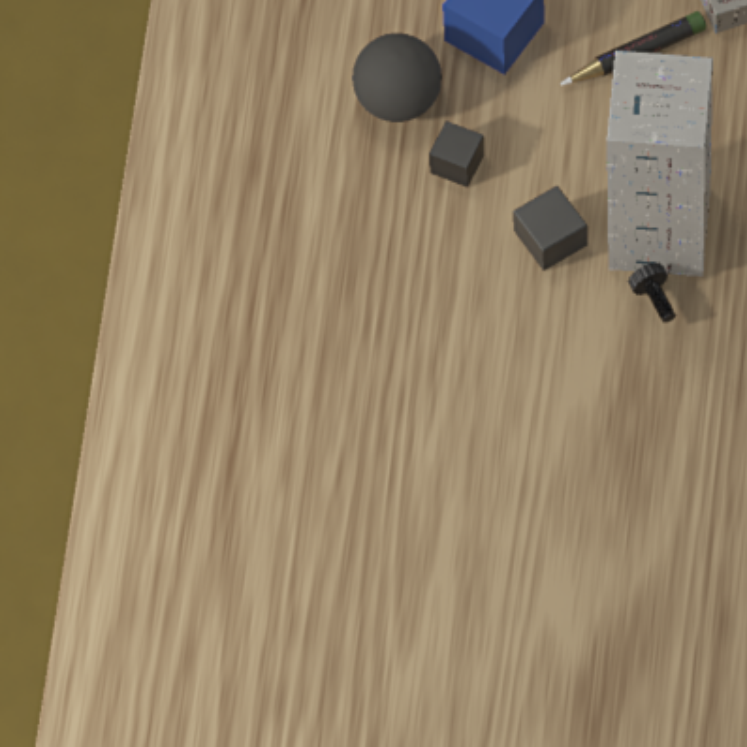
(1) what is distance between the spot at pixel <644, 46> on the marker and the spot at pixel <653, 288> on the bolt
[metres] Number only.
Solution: 0.21
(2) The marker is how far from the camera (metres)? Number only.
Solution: 4.53
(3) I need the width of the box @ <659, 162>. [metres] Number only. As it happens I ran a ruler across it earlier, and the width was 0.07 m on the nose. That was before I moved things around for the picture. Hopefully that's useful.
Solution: 0.07
